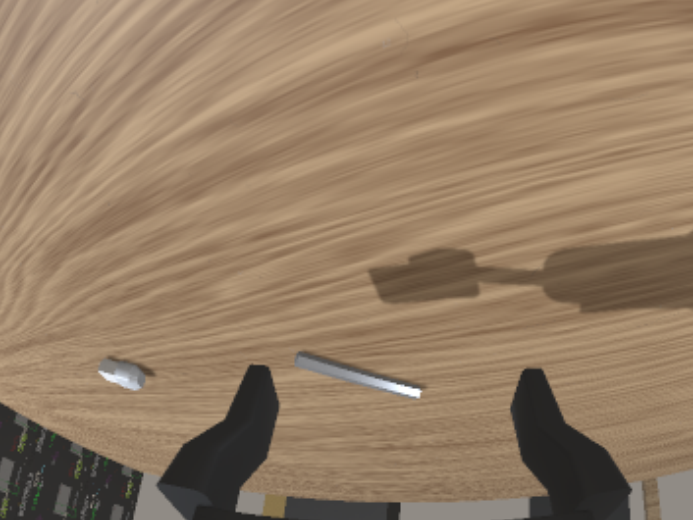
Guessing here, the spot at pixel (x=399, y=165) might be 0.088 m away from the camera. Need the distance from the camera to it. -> approximately 0.121 m
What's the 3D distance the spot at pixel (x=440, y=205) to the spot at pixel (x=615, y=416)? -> approximately 0.261 m
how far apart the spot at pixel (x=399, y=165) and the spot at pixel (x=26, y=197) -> approximately 0.17 m
